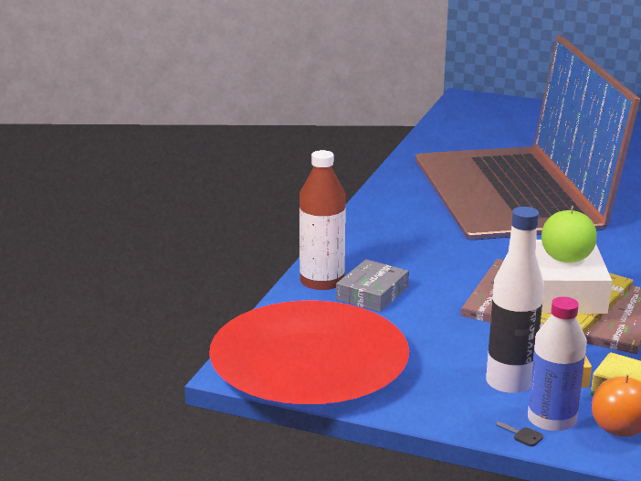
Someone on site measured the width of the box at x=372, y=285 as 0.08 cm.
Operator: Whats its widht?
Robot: It looks closer to 0.08 m, so I'd double-check that 0.08 cm.
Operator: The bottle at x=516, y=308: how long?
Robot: 0.24 m
